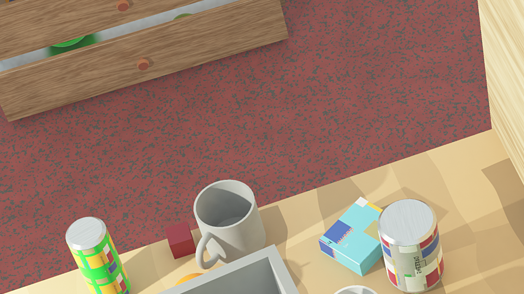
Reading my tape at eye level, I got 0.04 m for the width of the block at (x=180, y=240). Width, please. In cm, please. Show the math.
Actual size ≈ 4.0 cm, as given
No estimate is needed, so the answer is 4.0 cm.
